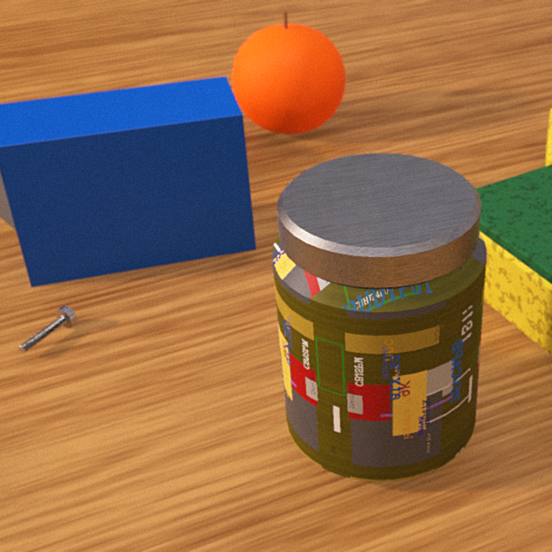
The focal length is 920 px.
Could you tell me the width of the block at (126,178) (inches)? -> approx. 4.2 inches
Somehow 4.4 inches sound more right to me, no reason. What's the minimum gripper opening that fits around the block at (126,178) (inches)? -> approx. 4.2 inches
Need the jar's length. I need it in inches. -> approx. 4.5 inches
